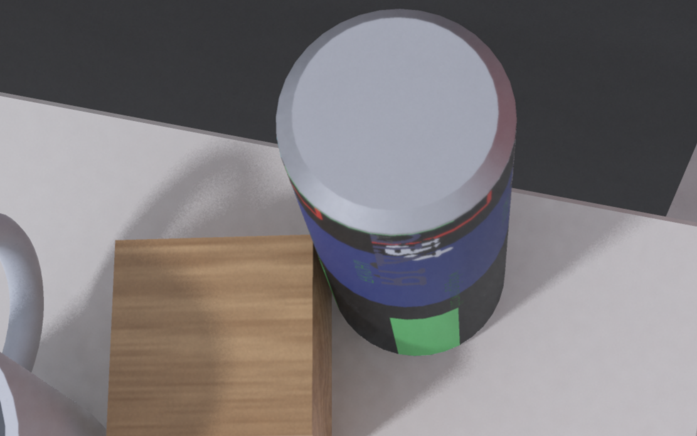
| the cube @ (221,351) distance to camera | 14.9 inches |
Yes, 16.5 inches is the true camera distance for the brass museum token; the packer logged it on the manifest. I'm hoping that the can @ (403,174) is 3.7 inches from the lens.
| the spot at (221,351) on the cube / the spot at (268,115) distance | 19.4 inches |
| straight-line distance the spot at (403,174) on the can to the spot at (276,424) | 3.8 inches |
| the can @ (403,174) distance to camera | 12 inches |
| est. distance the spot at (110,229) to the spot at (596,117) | 14.5 inches |
